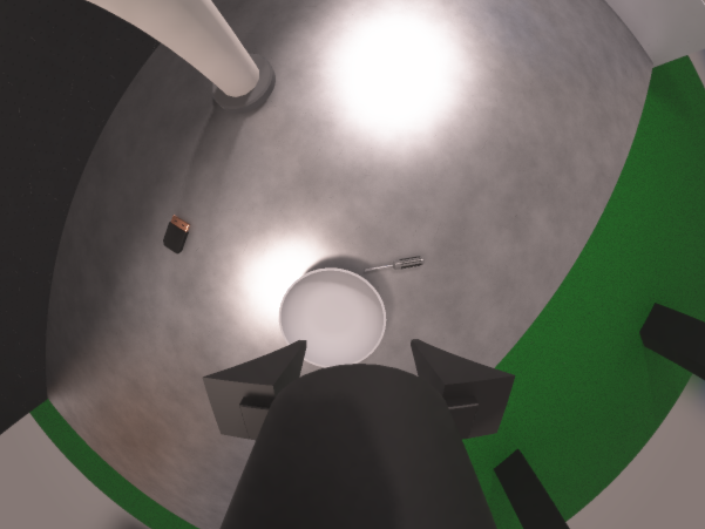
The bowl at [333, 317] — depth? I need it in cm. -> 36.1cm or so.
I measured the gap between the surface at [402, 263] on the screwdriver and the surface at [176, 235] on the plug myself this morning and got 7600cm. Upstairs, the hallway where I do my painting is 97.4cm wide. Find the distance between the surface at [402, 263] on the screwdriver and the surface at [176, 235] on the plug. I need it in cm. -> About 31.5cm, going by the photo. Is 7600cm a typo?
